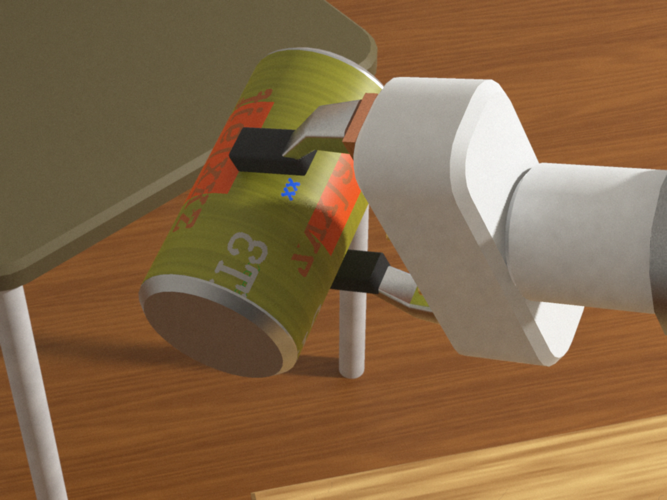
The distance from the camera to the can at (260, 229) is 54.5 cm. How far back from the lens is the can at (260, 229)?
54.5 cm
